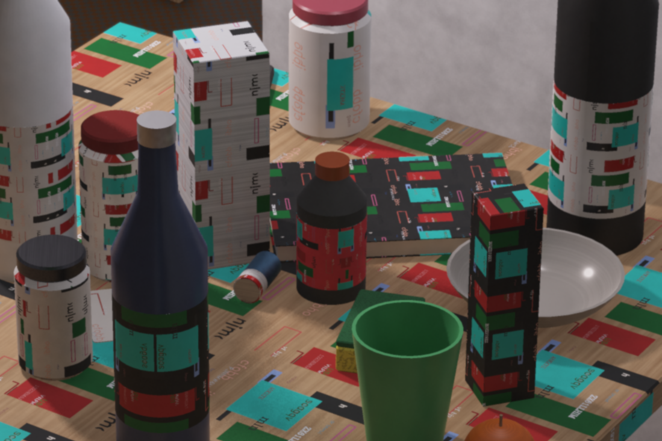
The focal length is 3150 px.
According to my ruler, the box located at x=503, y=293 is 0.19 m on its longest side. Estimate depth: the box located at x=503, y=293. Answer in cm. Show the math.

Physical size ~ 19.0 cm (as stated)
Edge pixels: (500, 403), (508, 186)
Size in pixels = sqrt((508 - 500)**2 + (403 - 186)**2) = 217 px
Distance = focal length * physical size / size in pixels = 3150 * 19.0 / 217 = 275.8 cm
